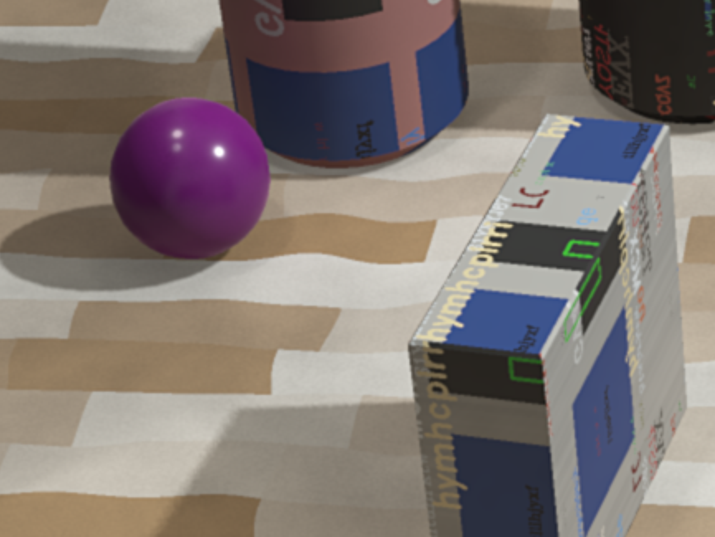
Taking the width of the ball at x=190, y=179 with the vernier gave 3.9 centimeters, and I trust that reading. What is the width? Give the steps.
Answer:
Real size = 3.9 cm (given)
No estimate is needed, so the answer is 3.9 cm.
